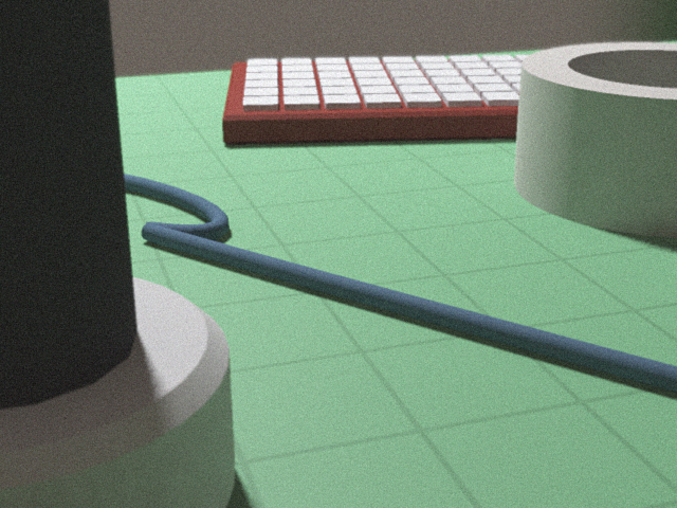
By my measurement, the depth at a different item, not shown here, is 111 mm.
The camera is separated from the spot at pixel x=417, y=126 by 460 mm.
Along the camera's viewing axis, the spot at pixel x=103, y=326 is 179 mm out.
